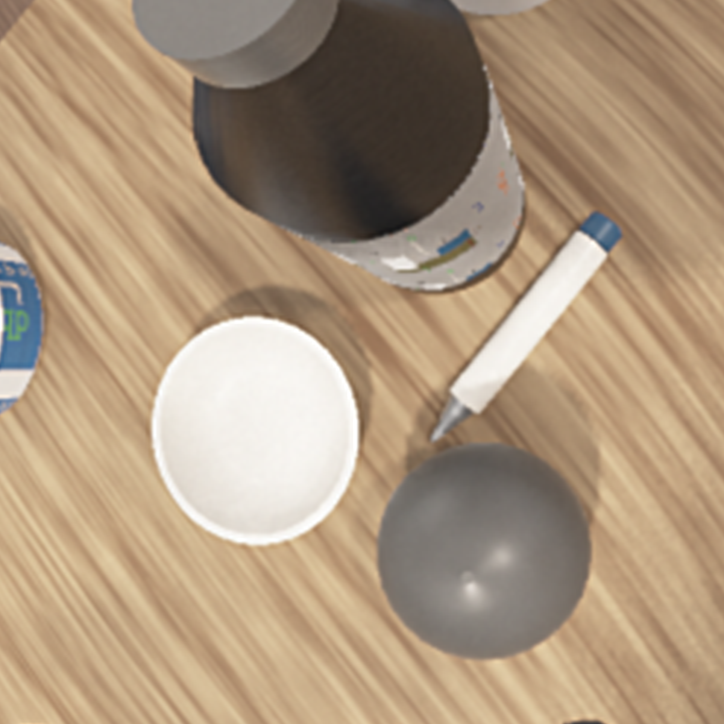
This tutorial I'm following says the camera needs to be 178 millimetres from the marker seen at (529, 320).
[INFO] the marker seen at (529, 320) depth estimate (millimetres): 237
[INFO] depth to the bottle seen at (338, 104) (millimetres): 125
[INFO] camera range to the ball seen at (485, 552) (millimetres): 186
